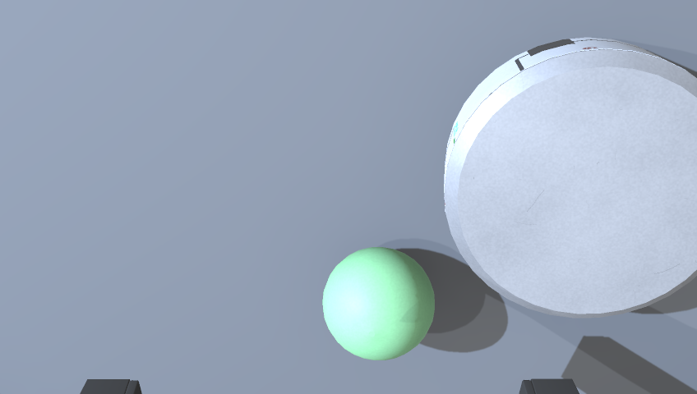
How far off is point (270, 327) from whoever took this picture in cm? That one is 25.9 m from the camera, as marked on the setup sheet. Roughly 25.9 centimetres. The 25.9 m figure must have the wrong number or unit.
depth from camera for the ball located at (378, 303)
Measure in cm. 20.4 centimetres
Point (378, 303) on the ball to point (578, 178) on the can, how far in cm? 7.3 centimetres
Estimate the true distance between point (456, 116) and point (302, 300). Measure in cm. 9.6 centimetres
